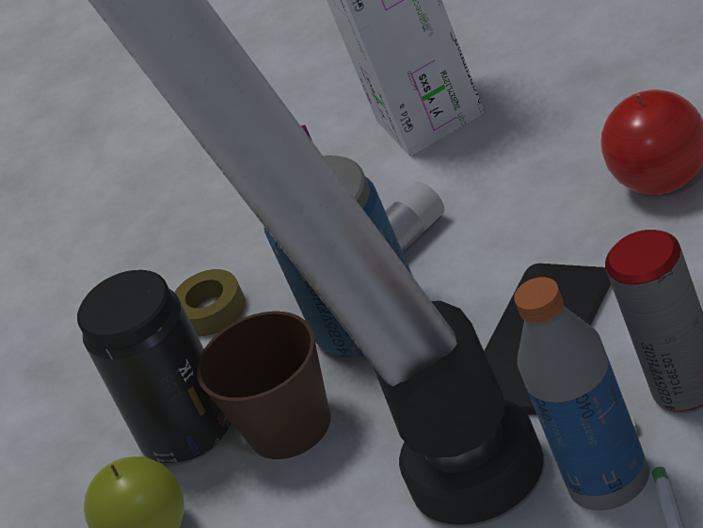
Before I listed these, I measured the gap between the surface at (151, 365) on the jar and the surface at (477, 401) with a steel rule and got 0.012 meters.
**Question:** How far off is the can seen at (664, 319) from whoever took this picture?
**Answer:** Estimated at 2.03 meters.

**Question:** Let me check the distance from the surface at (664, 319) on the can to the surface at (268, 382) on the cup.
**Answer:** The distance is about 0.34 meters.

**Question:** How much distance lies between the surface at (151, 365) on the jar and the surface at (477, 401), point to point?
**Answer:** It looks closer to 0.27 meters, so I'd double-check that 0.012 meters.

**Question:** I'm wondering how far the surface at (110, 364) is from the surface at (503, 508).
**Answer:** I'd say 0.31 meters.

